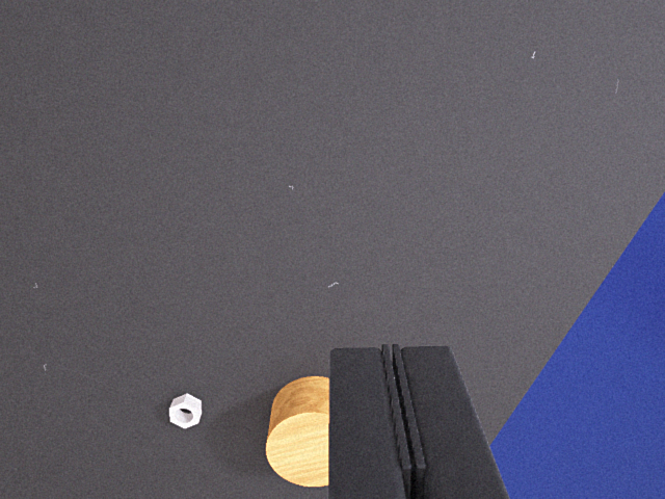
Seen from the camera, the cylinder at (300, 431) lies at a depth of 29.3 cm.
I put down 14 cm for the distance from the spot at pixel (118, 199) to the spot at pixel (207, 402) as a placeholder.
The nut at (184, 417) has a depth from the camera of 32.3 cm.
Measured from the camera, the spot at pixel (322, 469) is 30.3 cm away.
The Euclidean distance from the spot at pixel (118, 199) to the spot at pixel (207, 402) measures 12.9 cm.
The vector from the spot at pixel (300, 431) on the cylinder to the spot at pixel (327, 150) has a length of 14.8 cm.
